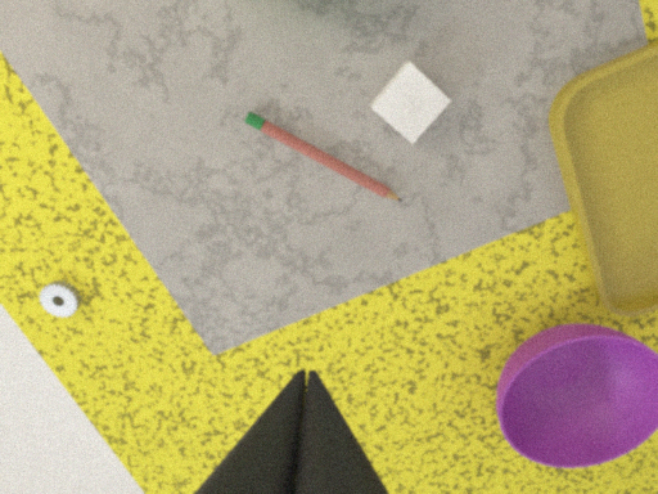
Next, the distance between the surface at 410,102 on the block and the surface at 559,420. 35.2 centimeters.
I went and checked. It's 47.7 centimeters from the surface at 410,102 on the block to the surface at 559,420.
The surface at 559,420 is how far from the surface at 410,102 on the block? 47.7 centimeters.
